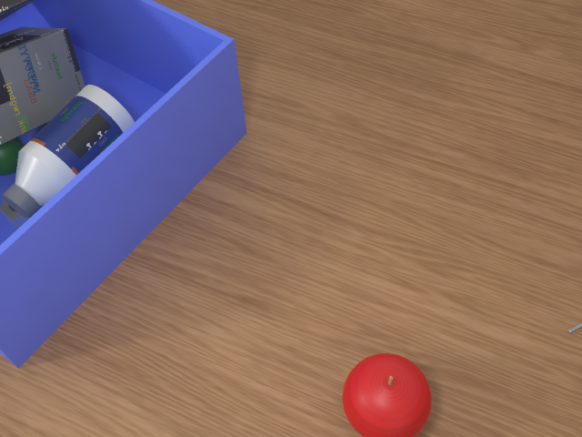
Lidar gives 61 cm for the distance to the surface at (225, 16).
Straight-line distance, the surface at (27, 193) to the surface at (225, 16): 25 cm.
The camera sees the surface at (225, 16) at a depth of 61 cm.
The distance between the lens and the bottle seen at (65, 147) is 46 cm.
